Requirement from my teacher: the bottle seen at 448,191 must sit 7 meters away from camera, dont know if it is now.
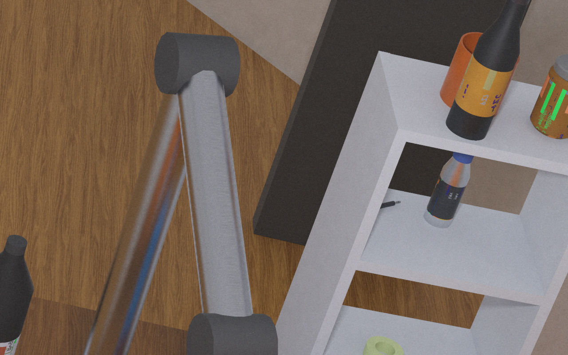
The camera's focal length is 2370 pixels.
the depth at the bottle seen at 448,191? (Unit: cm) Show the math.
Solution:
Physical span ≈ 4.2 cm
Endpoints: (436, 183), (462, 194)
Span in pixels = √((462 − 436)² + (194 − 183)²) = 28 px
Distance = focal length × physical span / span in pixels = 2370 × 4.2 / 28 = 355.5 cm
